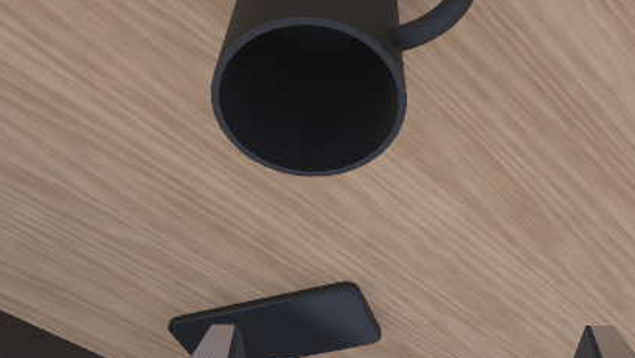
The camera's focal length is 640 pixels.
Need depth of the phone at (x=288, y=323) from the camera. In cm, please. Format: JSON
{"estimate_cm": 49.3}
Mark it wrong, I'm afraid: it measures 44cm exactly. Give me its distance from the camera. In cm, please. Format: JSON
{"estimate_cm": 44}
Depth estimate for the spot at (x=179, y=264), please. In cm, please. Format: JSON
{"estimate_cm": 41.4}
